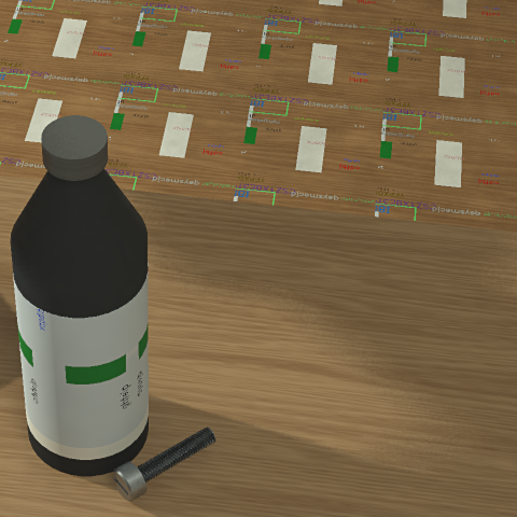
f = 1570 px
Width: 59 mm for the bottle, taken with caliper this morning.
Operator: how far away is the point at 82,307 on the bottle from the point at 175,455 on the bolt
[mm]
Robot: about 119 mm
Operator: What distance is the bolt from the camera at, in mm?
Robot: about 763 mm
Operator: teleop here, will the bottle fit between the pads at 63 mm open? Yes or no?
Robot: yes
